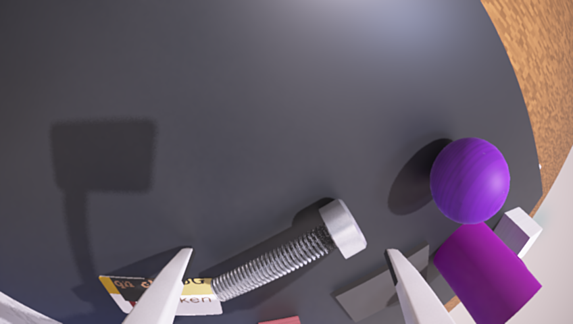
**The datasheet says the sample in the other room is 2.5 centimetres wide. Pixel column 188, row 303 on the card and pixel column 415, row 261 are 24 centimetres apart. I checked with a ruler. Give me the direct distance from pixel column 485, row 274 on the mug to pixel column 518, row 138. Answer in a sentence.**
It comes to 16 centimetres.

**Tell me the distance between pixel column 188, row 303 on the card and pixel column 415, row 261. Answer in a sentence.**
It's 24 centimetres.

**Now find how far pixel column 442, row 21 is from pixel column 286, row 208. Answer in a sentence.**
It comes to 16 centimetres.

